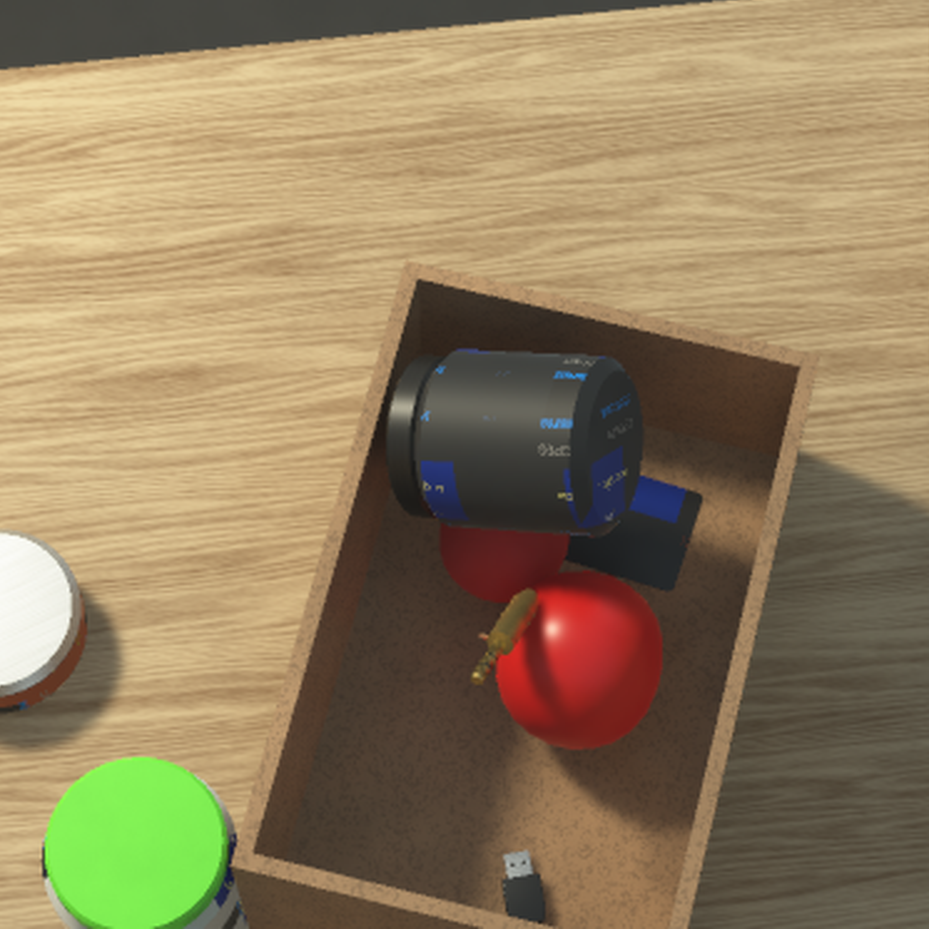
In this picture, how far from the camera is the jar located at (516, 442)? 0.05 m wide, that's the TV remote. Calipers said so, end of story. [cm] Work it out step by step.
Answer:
Real size ≈ 7.9 cm
Endpoints: (510, 529), (518, 355)
Size in pixels = √((518 - 510)² + (529 - 355)²) = 174 px
Focal length ≈ 3310 px
Distance = focal length · real size / size in pixels = 3310 · 7.9 / 174 = 150.3 cm
